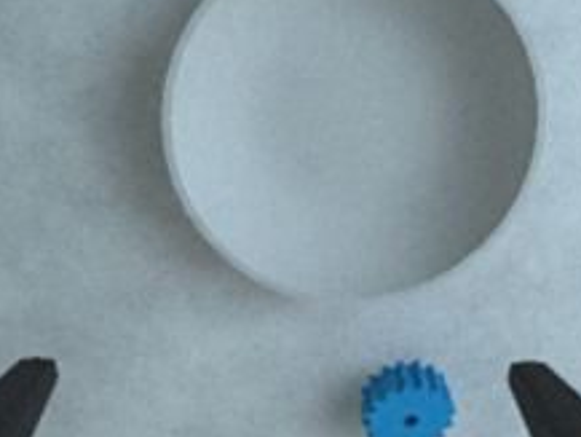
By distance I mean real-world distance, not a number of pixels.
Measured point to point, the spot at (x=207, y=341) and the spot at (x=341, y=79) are 12.4cm apart.
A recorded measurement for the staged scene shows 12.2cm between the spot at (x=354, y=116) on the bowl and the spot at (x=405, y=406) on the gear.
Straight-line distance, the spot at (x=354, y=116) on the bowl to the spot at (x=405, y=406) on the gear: 12.2cm.
